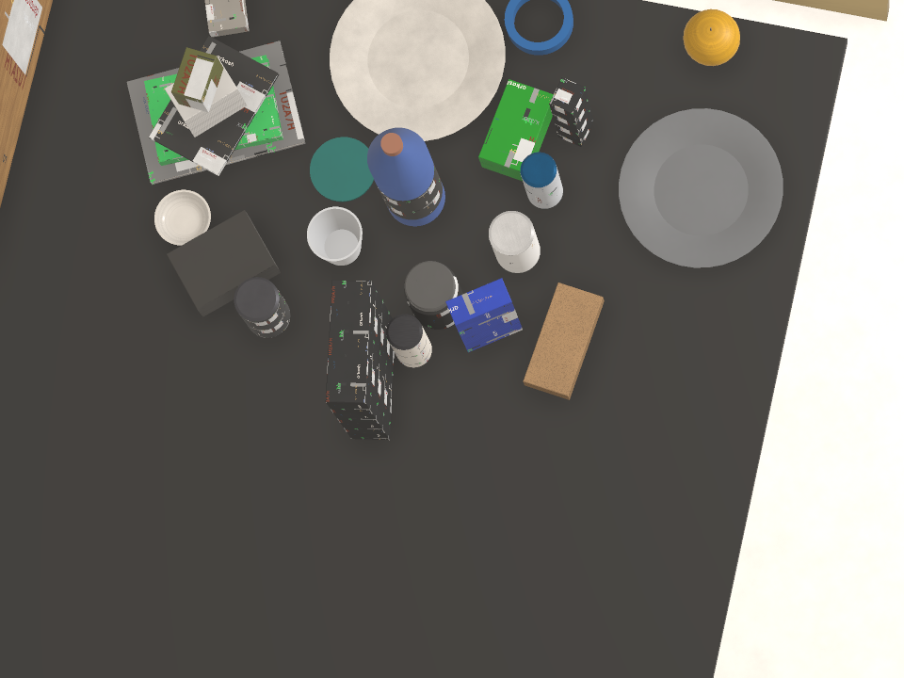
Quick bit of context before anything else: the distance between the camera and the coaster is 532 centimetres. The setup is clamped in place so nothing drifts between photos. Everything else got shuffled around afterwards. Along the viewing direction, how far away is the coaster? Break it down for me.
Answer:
Depth ≈ 532.0 cm, as given
Answer: 532.0 cm
